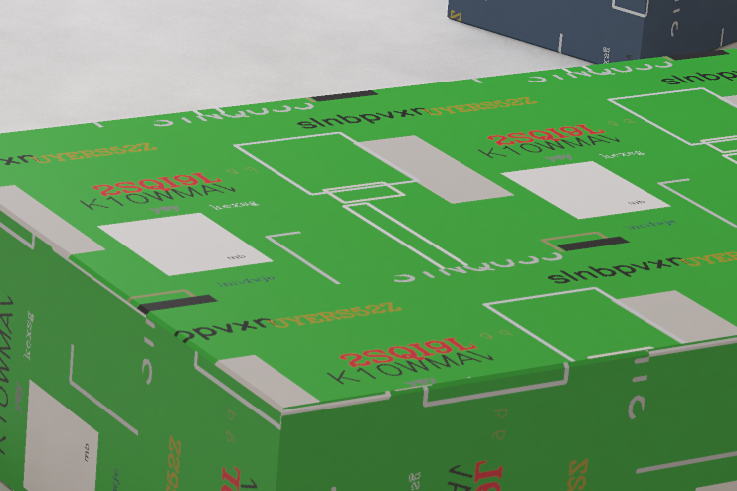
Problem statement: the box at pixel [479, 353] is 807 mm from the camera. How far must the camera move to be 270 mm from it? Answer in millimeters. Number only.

537

